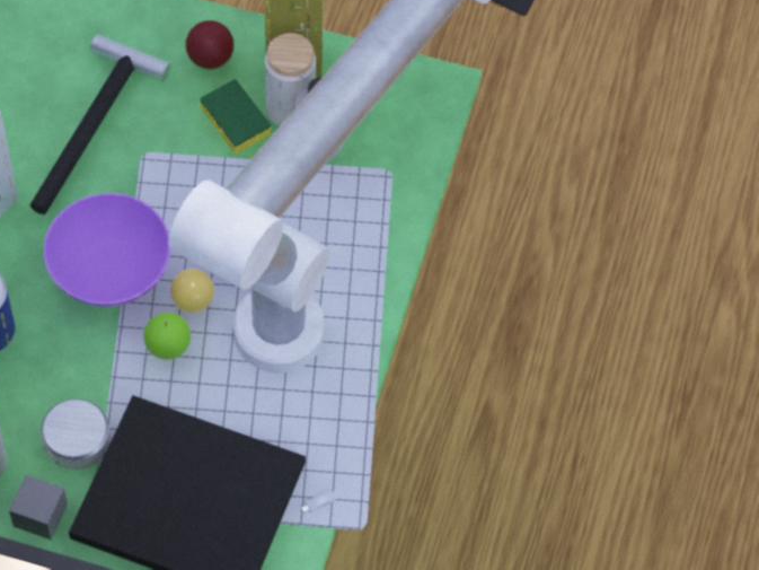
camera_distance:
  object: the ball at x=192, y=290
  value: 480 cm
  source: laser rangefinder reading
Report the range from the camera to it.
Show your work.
Distance: about 480.0 cm (as stated)
So the depth is 480.0 cm.
